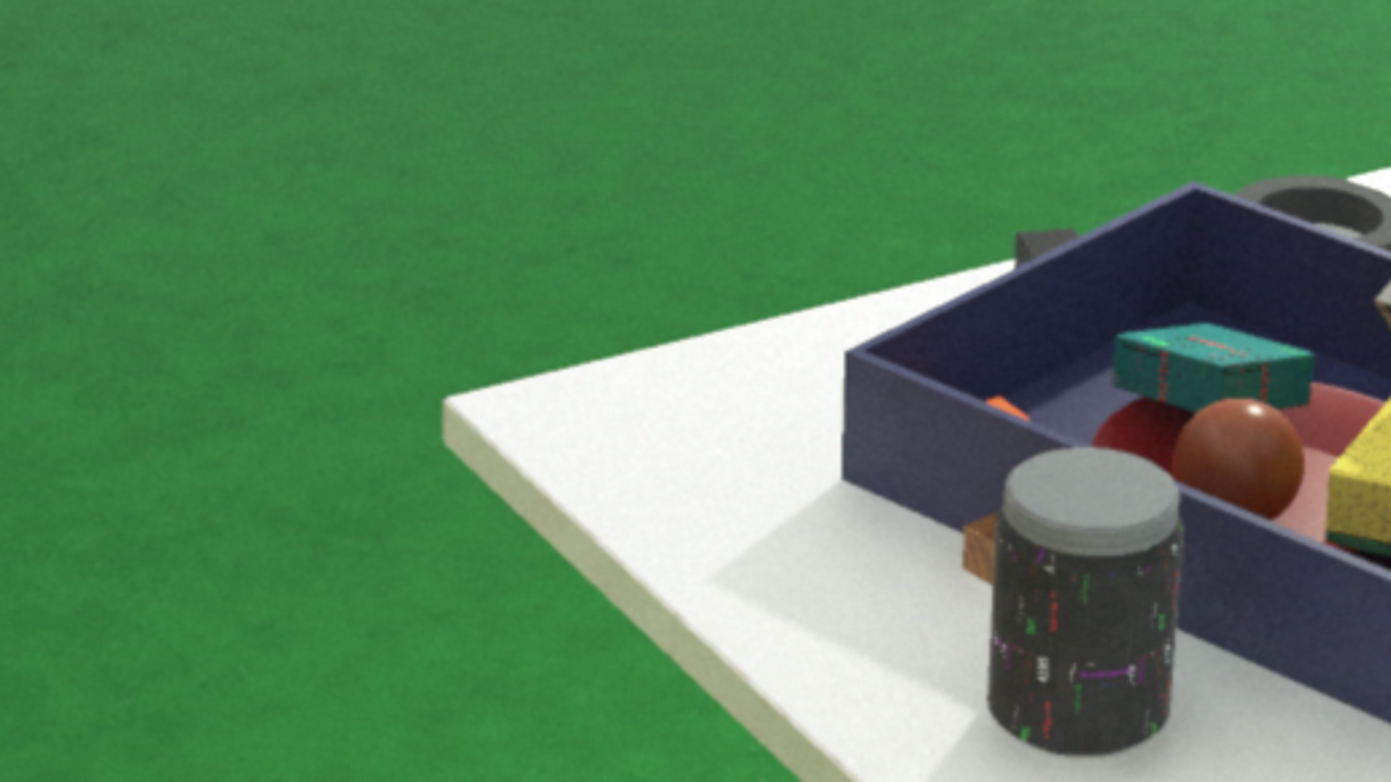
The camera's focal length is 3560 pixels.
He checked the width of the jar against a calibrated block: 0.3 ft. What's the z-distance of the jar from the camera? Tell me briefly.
5.8 ft from the camera.
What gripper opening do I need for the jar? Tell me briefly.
That's given as 0.3 ft.
